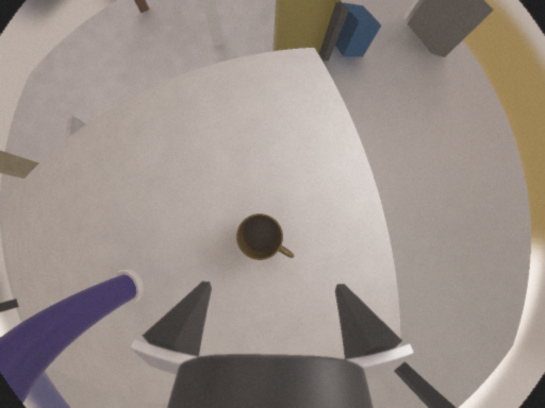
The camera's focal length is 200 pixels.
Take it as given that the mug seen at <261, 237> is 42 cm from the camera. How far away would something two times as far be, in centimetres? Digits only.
84
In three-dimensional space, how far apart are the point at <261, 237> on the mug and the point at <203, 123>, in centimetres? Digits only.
30.6
